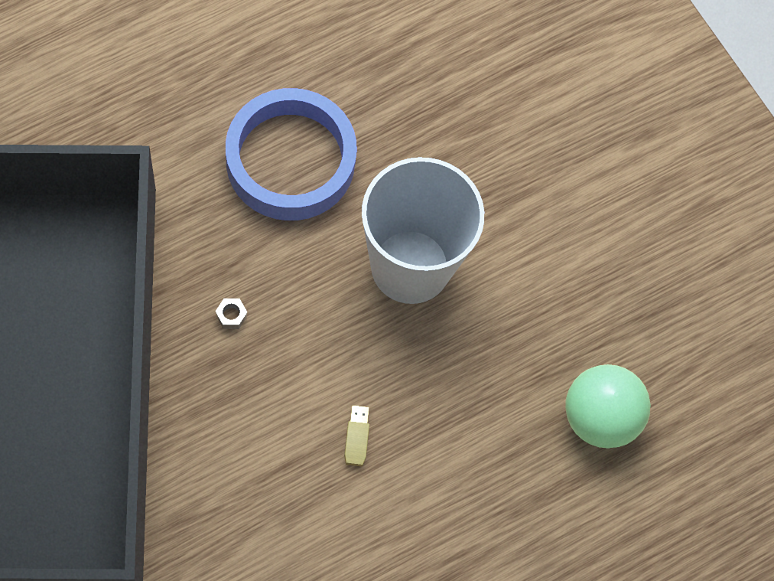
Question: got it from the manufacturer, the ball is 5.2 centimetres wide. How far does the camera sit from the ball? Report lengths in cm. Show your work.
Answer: Physical size = 5.2 cm (as stated)
Edge pixels: (565, 406), (649, 406)
Size in the image = 649 - 565 = 84 px
Focal length ≈ 1650 px
Distance from the camera = focal length · physical size / size in the image = 1650 · 5.2 / 84 = 102.1 cm
